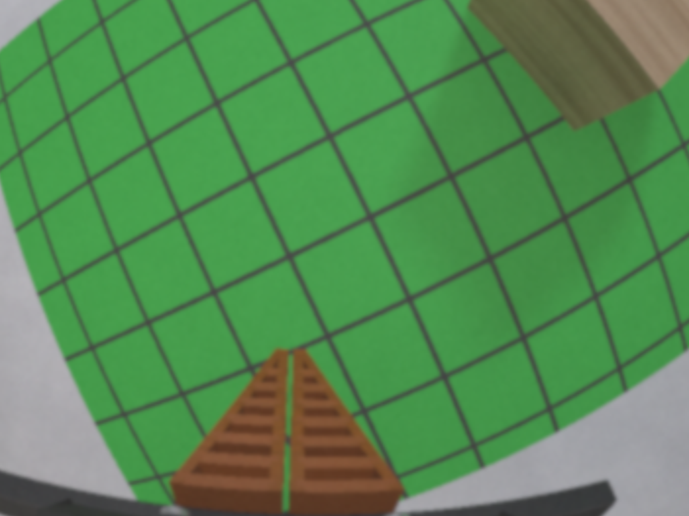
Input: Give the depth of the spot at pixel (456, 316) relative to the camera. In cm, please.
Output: 14.5 centimeters.
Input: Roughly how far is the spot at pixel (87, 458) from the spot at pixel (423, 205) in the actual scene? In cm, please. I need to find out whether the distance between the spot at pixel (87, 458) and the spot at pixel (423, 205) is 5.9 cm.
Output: 16.3 centimeters.
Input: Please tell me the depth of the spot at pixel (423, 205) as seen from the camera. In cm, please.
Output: 14.3 centimeters.
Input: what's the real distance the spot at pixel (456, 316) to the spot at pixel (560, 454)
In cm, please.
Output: 6.6 centimeters.
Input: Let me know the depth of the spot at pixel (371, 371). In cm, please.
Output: 14.8 centimeters.
